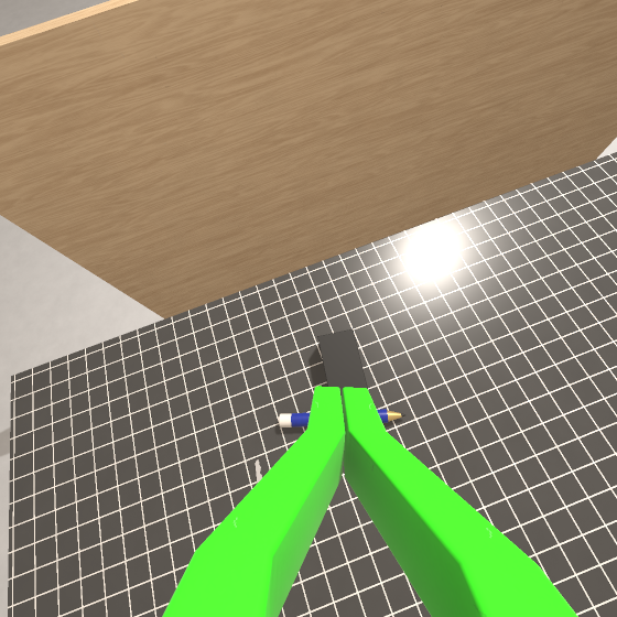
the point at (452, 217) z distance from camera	46.7 cm
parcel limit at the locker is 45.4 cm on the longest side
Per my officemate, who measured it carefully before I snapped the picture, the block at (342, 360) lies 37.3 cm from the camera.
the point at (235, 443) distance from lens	38.3 cm
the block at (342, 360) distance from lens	37.3 cm
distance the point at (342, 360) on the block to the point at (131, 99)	48.2 cm
